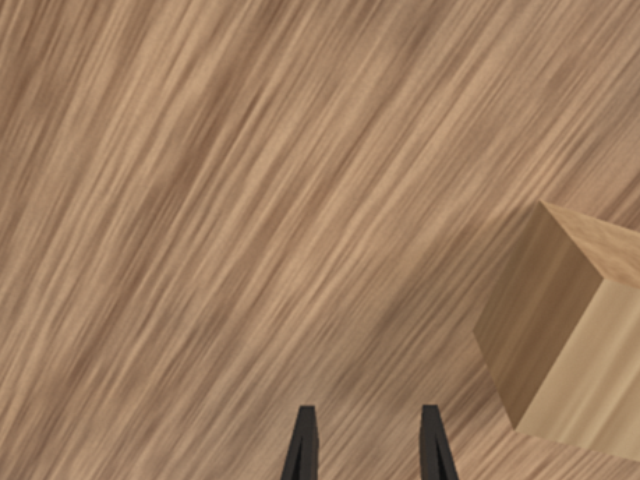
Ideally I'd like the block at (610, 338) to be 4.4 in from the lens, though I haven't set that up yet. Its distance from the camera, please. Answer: about 5.2 in
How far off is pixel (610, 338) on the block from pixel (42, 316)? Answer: about 5.1 in
